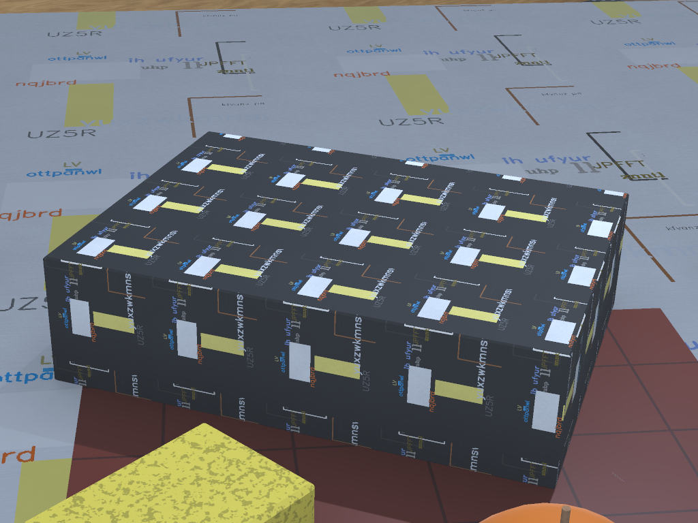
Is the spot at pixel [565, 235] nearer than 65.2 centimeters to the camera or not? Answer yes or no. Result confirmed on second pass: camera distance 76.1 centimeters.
no
